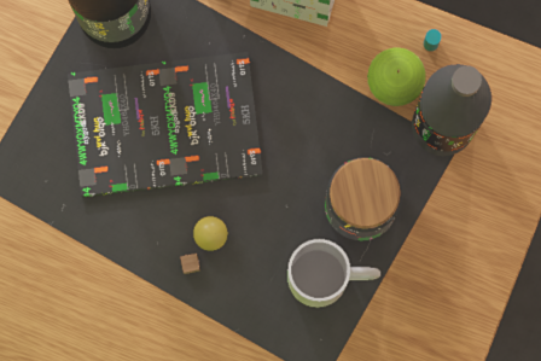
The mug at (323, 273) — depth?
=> 235 cm.
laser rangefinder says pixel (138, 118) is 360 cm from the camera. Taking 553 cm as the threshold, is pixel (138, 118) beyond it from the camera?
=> Nope.
